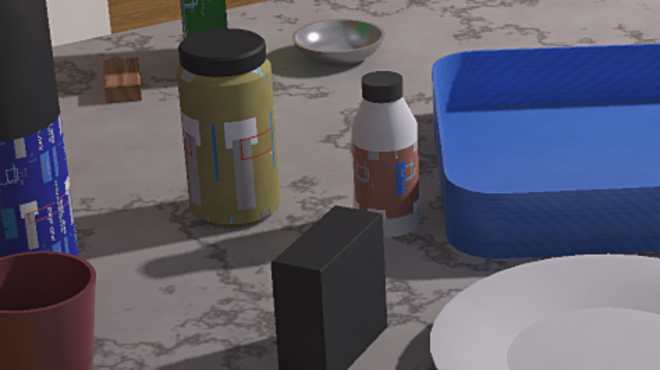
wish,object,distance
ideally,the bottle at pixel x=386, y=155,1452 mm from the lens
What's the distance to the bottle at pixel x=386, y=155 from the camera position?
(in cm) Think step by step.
Actual size ≈ 12.2 cm
Endpoints: (381, 71), (388, 235)
Apparent size = √((388 − 381)² + (235 − 71)²) = 164 px
Focal length ≈ 1940 px
Distance = focal length × actual size ÷ apparent size = 1940 × 12.2 ÷ 164 = 144.3 cm
